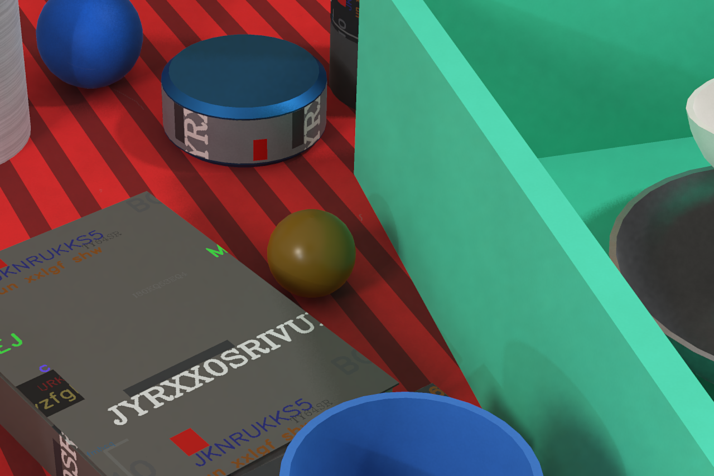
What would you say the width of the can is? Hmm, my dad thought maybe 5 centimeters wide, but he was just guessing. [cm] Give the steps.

Distance ≈ 83.1 cm
Opposite edges: (162, 100), (326, 100)
Size in pixels = 326 - 162 = 164 px
Focal length ≈ 1640 px
Physical size = distance · size in pixels / focal length = 83.1 · 164 / 1640 = 8.3 cm
